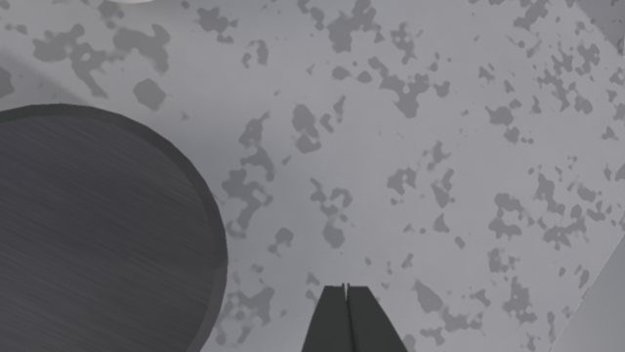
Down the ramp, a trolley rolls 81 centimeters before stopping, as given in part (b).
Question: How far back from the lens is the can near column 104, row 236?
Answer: 13 centimeters.

